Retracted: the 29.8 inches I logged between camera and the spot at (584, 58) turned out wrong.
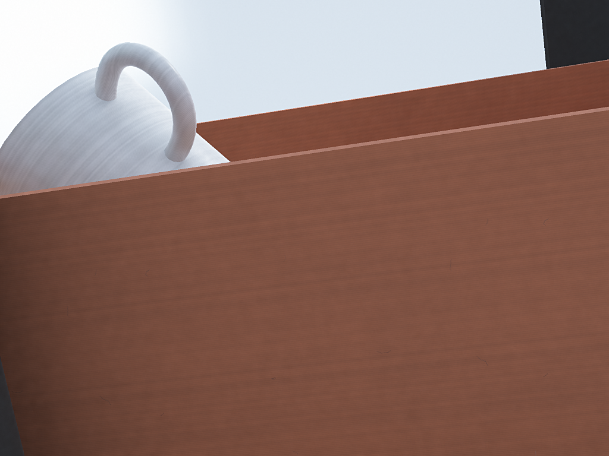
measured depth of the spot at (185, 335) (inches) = 9.7
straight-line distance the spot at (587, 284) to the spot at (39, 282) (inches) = 6.5
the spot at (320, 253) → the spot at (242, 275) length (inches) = 1
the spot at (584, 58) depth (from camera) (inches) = 23.1
